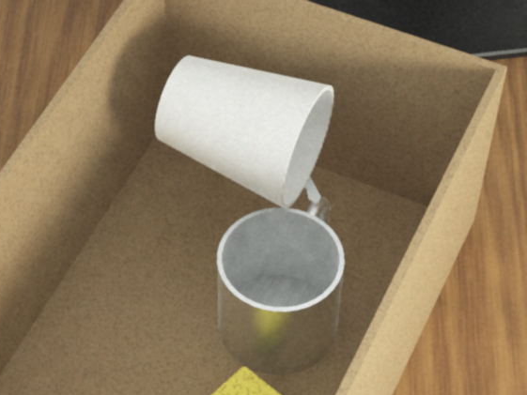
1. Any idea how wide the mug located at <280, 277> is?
8 cm
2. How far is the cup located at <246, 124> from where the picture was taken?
98 cm
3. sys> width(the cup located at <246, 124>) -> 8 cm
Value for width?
8 cm
